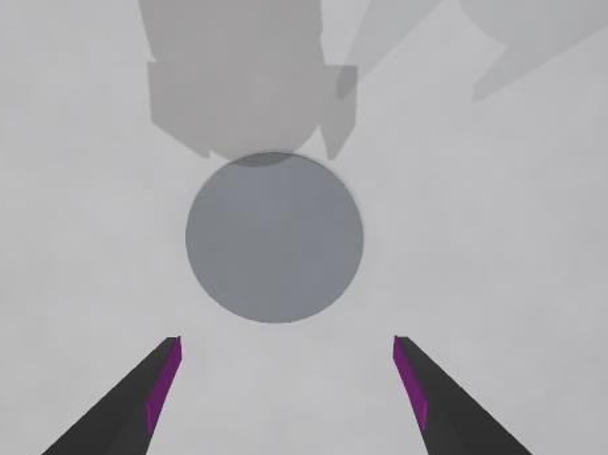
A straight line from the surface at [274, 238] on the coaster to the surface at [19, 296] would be 0.162 m long.
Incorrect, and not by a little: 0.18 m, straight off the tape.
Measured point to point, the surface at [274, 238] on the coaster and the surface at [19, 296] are 0.18 m apart.
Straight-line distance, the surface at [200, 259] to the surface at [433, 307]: 0.163 m.
